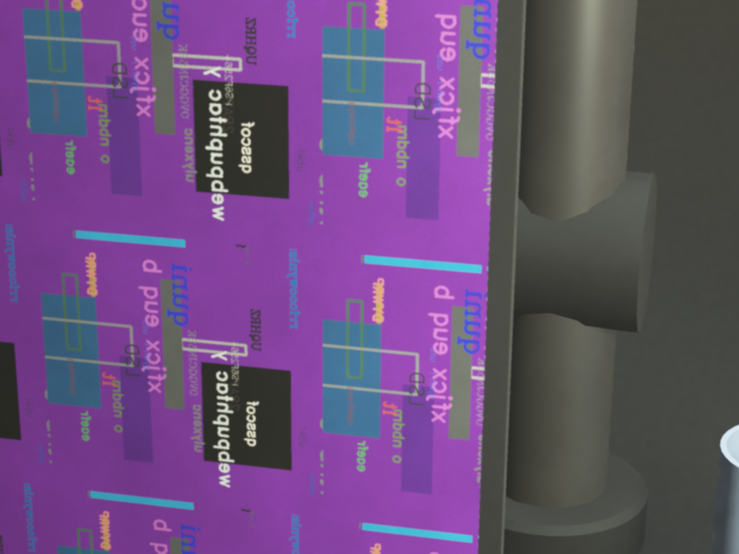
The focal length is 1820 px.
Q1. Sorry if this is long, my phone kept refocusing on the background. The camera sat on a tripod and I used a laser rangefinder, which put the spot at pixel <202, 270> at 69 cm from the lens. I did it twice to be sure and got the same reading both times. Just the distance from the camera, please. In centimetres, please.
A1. 69 cm

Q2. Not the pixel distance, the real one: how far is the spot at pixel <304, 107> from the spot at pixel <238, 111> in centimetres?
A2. approximately 2.5 cm

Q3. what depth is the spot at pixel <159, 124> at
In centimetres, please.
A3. approximately 67.2 cm

